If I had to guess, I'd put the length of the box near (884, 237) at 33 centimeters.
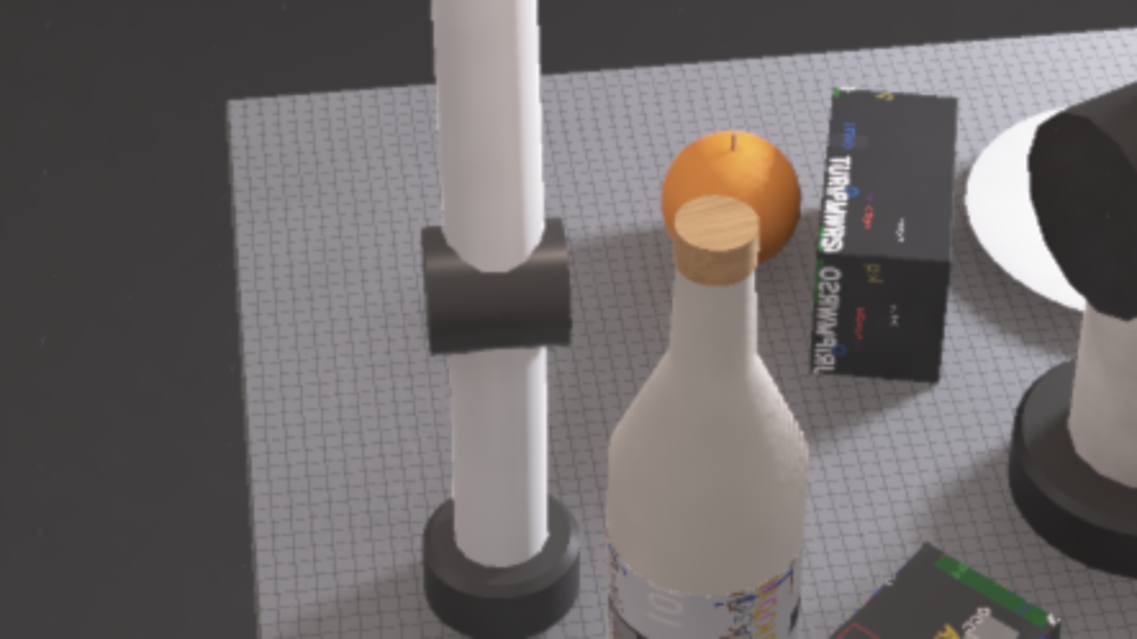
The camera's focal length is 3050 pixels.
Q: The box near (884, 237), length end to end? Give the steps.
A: Distance: about 147.3 cm
Endpoints: (874, 375), (897, 94)
Apparent size = sqrt((897 - 874)^2 + (375 - 94)^2) = 282 px
Physical size = distance * apparent size / focal length = 147.3 * 282 / 3050 = 13.6 cm
